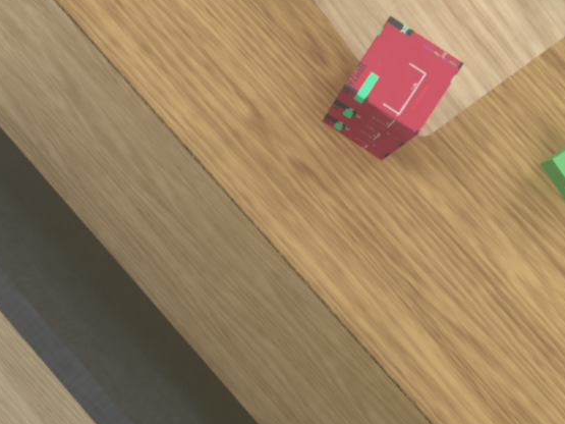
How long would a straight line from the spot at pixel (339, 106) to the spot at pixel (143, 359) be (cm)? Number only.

34.7

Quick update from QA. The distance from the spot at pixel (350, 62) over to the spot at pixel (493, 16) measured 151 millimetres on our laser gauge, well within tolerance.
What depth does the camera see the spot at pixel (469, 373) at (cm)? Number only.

106.4

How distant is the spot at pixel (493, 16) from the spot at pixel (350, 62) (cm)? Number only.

15.1

